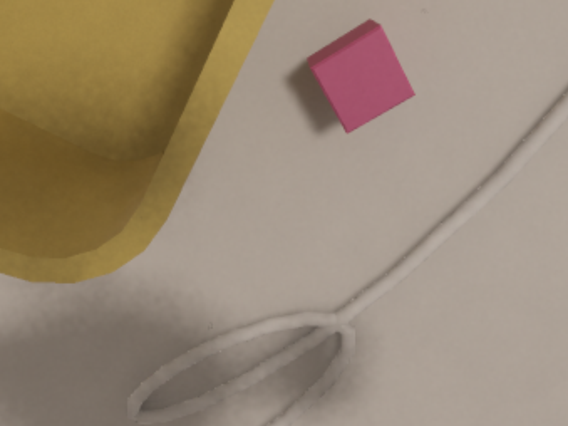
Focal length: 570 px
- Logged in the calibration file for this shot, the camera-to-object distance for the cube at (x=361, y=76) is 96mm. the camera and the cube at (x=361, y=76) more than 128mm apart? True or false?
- False
